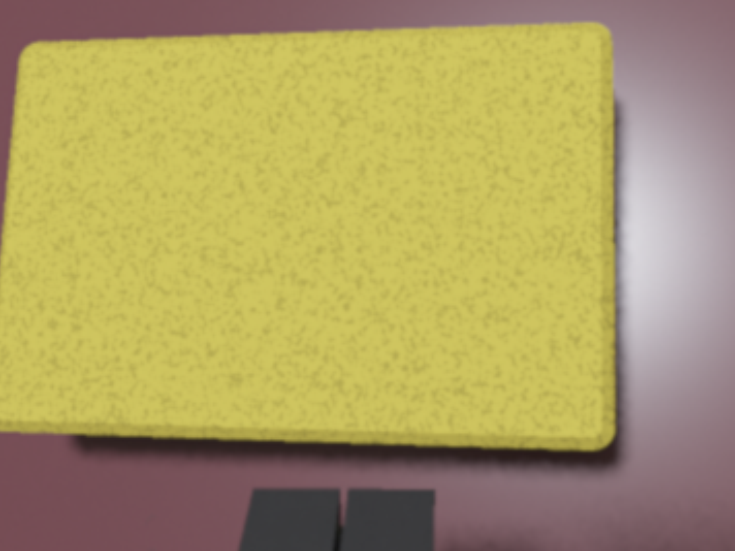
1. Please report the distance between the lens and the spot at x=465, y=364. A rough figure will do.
17 cm
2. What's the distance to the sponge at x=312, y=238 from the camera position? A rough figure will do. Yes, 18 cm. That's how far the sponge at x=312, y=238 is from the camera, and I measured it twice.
18 cm
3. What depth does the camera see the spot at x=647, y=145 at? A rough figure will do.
20 cm
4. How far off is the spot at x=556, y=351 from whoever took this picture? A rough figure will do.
17 cm
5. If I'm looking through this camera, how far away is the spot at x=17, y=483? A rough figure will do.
23 cm
